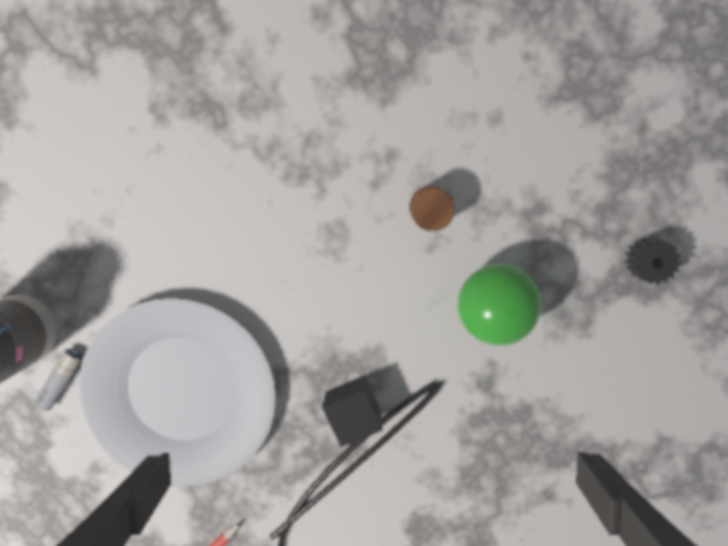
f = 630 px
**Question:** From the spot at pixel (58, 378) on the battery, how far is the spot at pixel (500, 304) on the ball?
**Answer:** 0.328 m

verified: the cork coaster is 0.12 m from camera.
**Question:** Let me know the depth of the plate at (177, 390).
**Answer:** 0.483 m

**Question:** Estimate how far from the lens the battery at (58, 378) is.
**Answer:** 0.472 m

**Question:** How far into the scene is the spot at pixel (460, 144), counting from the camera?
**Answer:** 0.449 m

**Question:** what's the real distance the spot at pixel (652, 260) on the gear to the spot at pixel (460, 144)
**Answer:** 0.155 m

